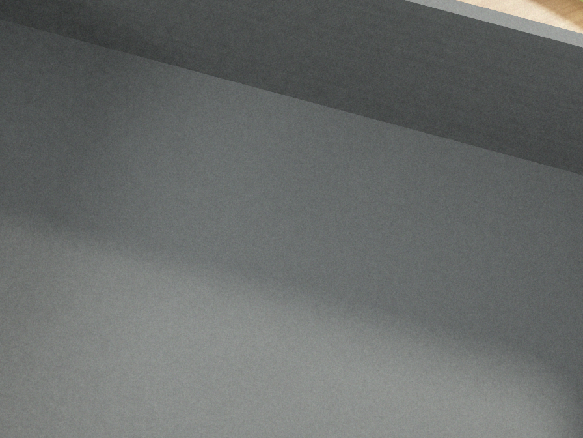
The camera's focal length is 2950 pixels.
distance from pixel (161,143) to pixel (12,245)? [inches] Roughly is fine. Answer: 2
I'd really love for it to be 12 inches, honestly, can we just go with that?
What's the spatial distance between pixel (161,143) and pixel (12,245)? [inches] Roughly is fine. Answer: 2
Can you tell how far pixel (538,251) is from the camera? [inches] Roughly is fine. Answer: 28
